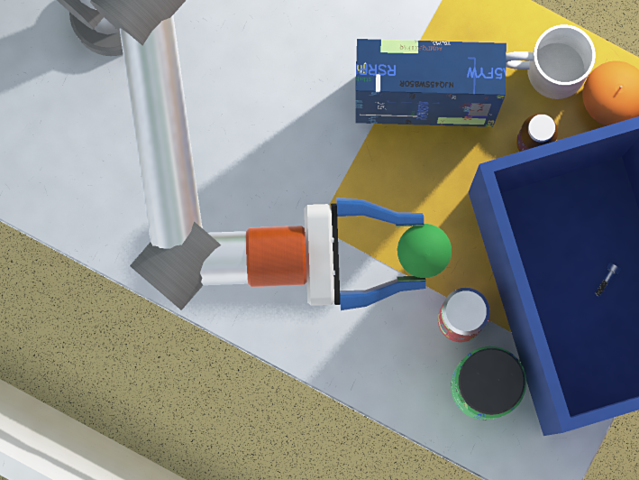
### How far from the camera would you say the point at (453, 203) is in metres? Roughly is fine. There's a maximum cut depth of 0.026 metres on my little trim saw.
It's about 2.3 metres away.

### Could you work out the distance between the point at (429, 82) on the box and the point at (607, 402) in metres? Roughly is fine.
My estimate is 0.4 metres.

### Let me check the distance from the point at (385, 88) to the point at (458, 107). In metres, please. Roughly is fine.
My estimate is 0.1 metres.

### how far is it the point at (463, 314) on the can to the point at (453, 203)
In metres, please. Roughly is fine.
Somewhere around 0.2 metres.

